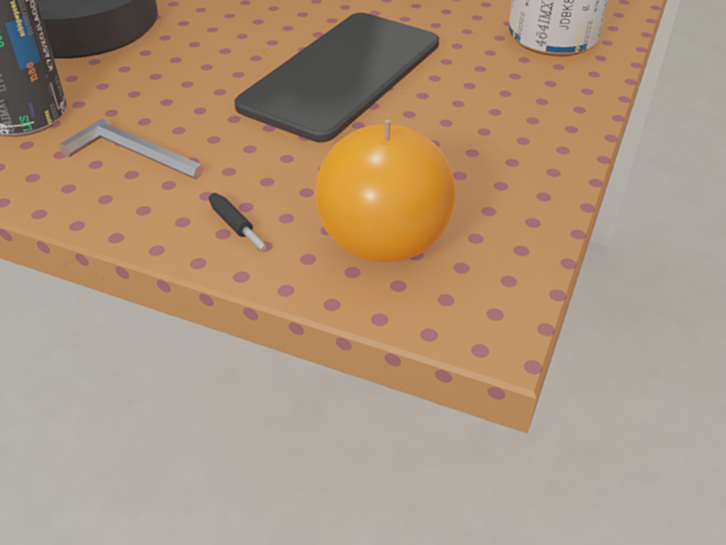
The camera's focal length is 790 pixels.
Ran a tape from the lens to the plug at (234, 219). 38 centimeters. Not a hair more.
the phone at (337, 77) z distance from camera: 47.9 centimeters
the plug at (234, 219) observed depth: 38 centimeters
